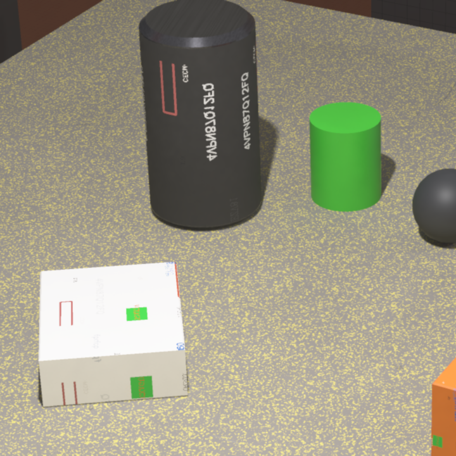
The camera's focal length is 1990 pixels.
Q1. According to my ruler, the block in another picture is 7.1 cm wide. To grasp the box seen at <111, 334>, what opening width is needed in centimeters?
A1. 7.2 centimetres

